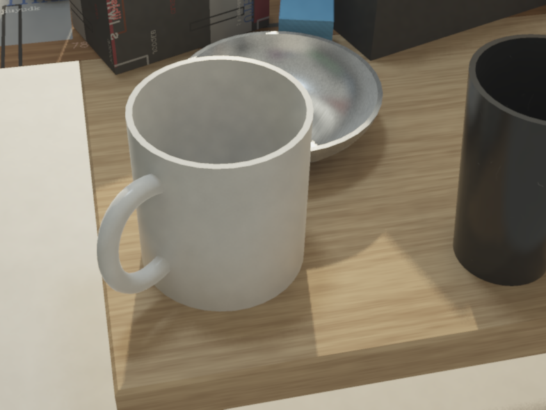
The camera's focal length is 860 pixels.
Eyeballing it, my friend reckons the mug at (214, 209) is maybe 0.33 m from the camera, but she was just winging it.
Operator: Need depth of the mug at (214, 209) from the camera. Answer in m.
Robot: The camera is 0.387 m from the mug at (214, 209).
